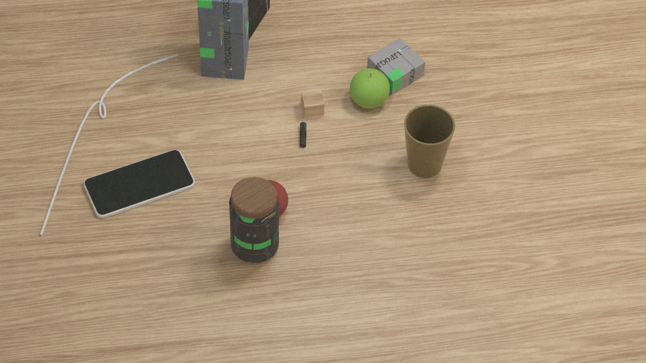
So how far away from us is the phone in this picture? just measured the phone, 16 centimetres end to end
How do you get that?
Physical size ≈ 16.0 cm, as given
Edge pixels: (89, 200), (187, 167)
Size in the image = √((187 - 89)² + (200 - 167)²) = 103 px
Focal length ≈ 1660 px
Distance = focal length · physical size / size in the image = 1660 · 16.0 / 103 = 257.9 cm
